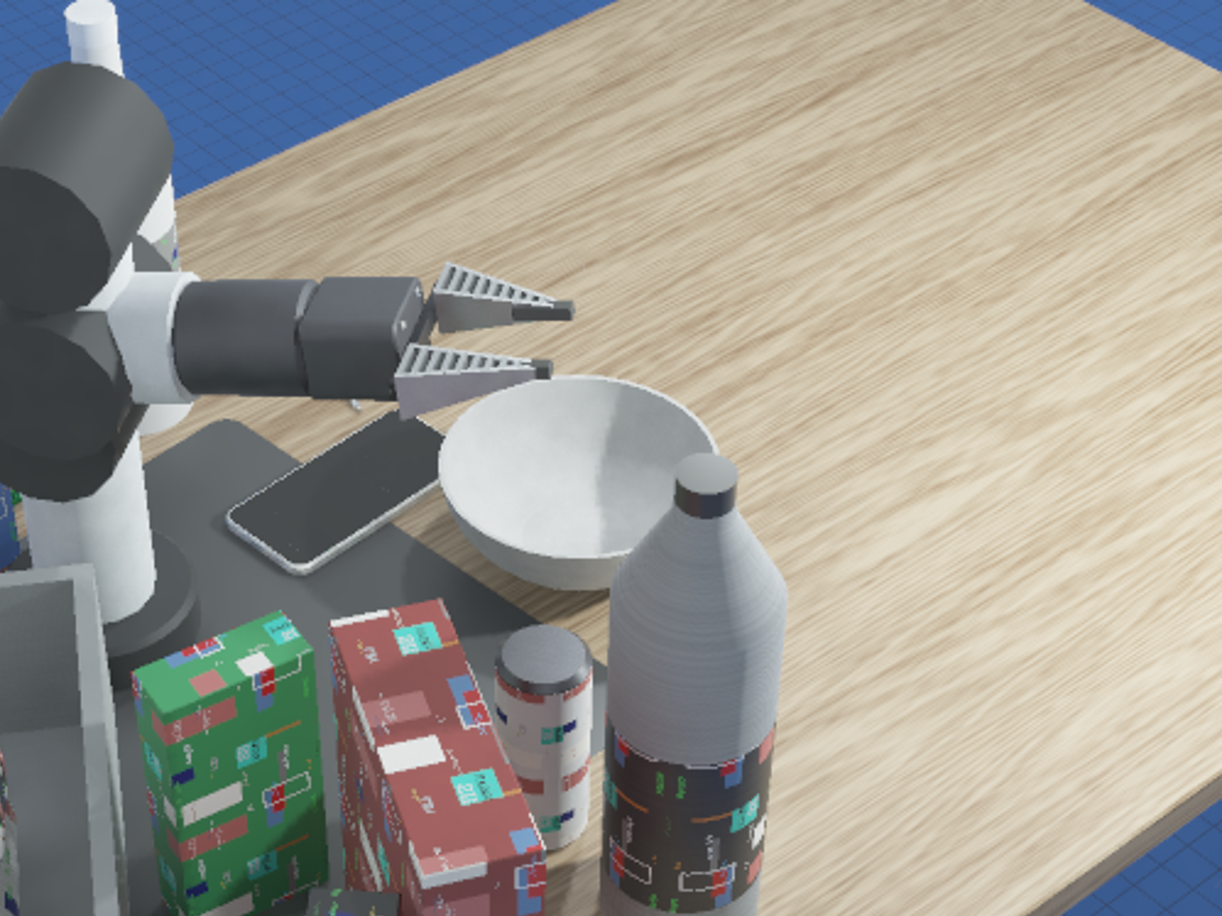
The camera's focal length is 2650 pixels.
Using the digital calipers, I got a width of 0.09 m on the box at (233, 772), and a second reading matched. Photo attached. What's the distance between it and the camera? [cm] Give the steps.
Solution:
Real size = 9.0 cm (as stated)
Opposite edges: (149, 788), (319, 765)
Size in pixels = √((319 - 149)² + (788 - 765)²) = 172 px
Distance = focal length · real size / size in pixels = 2650 · 9.0 / 172 = 138.7 cm
